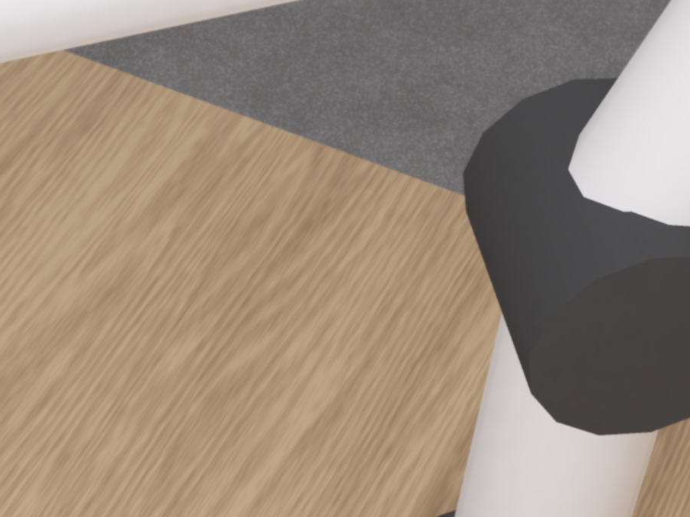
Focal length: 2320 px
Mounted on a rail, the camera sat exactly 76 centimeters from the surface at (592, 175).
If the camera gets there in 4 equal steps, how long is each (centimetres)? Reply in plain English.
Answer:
It works out to 19 centimeters.
